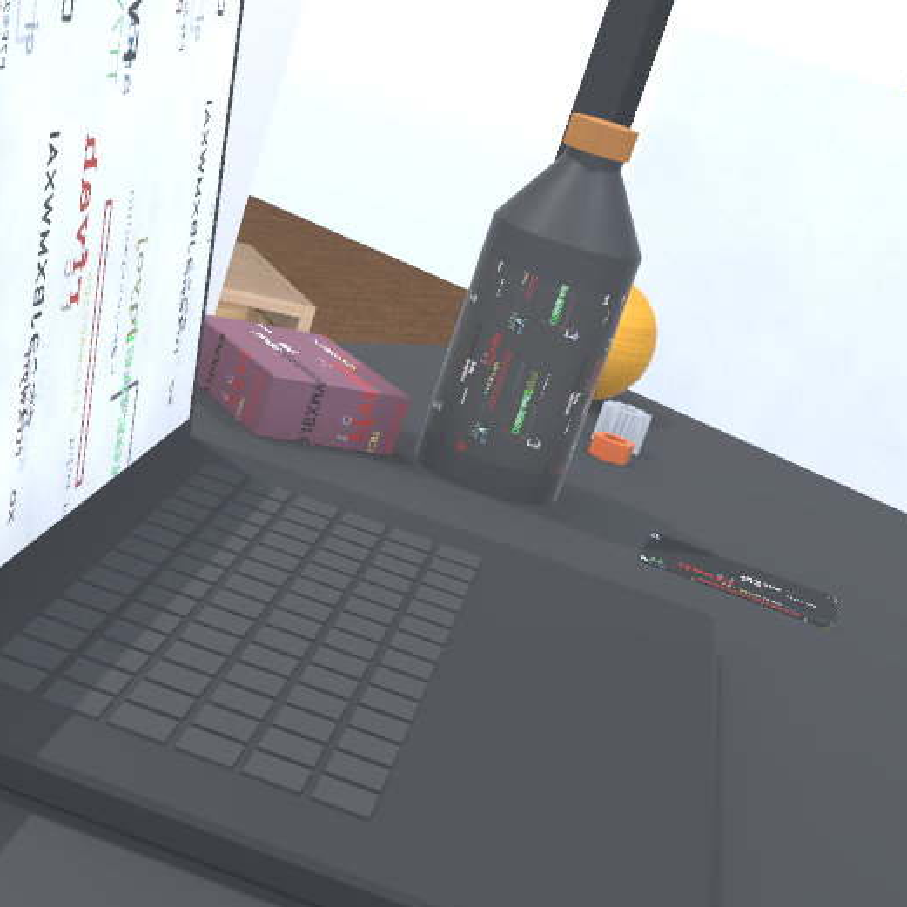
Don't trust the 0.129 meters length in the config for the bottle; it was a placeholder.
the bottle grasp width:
0.066 meters
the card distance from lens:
0.898 meters
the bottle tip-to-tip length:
0.168 meters
